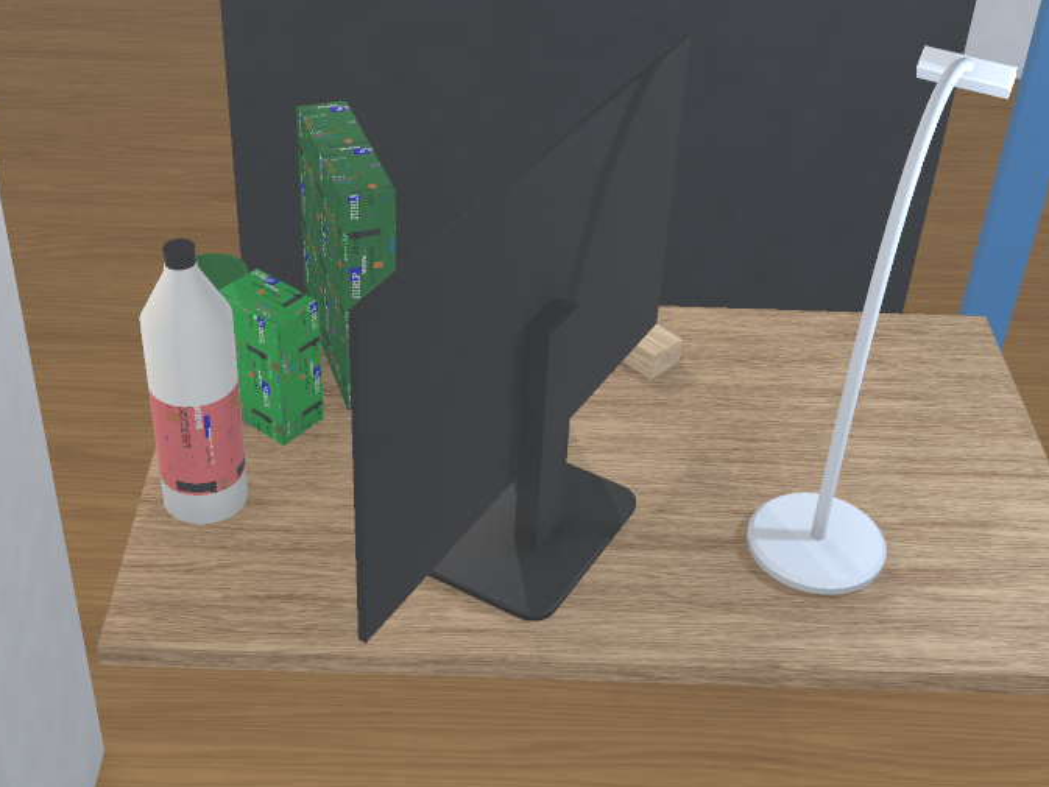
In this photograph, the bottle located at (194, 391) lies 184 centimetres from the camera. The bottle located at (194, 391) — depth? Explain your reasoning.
Depth = 184.0 cm (given)
Answer: 184.0 cm
